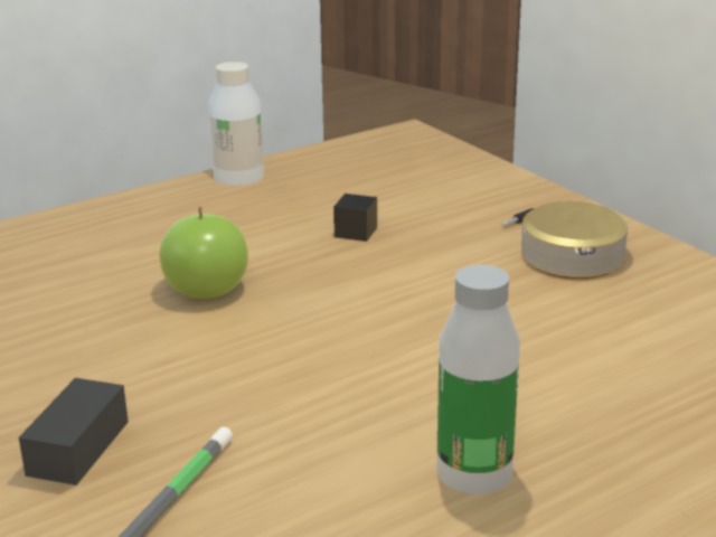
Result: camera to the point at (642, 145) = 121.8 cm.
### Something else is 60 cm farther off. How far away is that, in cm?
181.8 cm

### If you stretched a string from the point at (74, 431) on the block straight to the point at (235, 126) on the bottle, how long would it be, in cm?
45.4 cm

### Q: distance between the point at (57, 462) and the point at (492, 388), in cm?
26.4 cm

